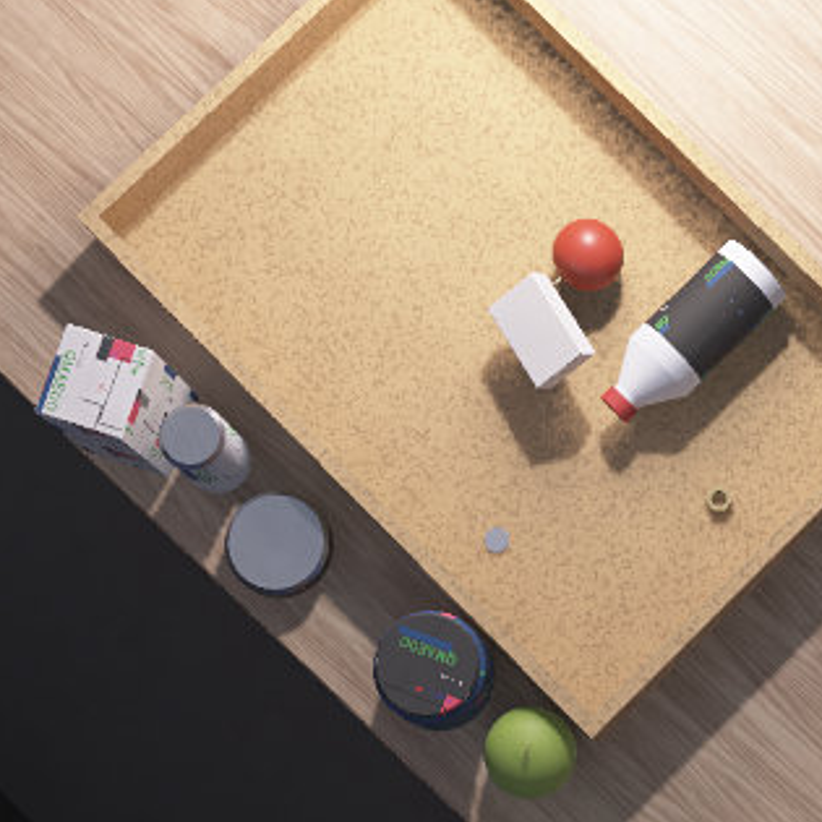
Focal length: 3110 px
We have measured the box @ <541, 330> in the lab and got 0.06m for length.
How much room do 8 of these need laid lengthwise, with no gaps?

0.48m

